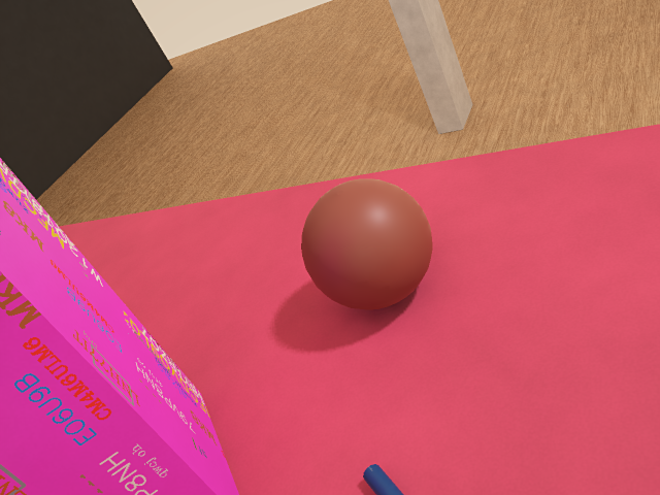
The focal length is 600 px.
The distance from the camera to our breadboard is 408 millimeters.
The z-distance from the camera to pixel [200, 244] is 298 millimeters.
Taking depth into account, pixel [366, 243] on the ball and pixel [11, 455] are 102 millimeters apart.
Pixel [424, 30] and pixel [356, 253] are 2055 millimeters apart.
